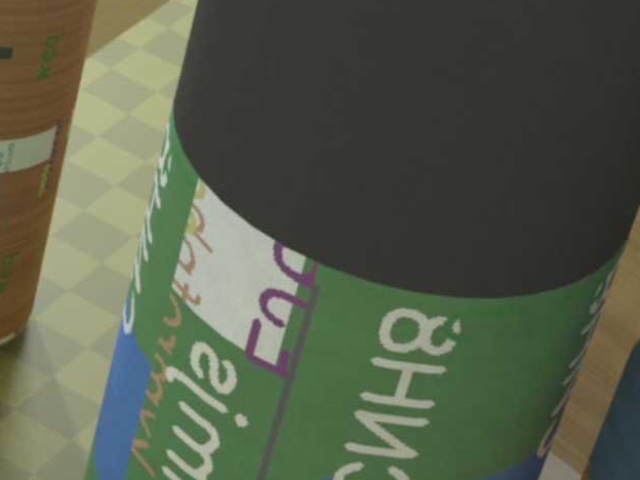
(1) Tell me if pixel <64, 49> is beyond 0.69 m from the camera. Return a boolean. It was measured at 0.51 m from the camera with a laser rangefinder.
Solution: false
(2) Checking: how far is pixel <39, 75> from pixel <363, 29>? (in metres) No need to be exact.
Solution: Taking depth into account, pixel <39, 75> and pixel <363, 29> are 0.16 m apart.
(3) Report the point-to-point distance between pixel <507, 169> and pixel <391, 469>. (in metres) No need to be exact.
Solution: Straight-line distance, pixel <507, 169> to pixel <391, 469>: 0.06 m.
